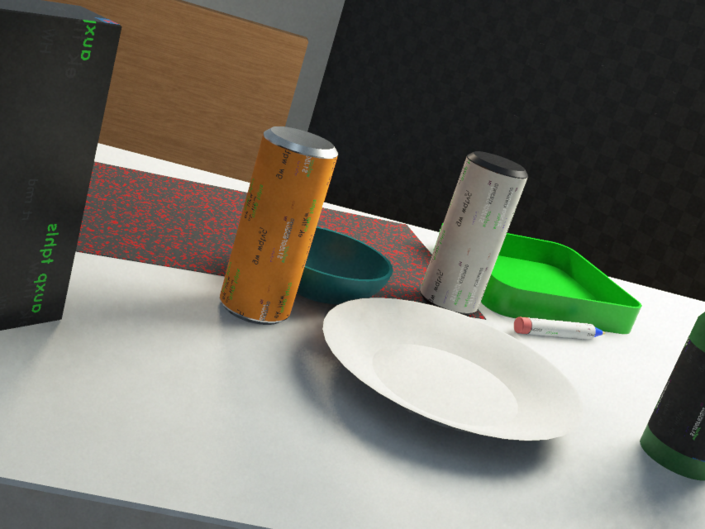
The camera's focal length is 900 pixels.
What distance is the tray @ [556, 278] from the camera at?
95.5 cm
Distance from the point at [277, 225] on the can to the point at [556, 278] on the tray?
43.6 cm
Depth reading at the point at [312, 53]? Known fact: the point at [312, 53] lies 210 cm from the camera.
210 cm
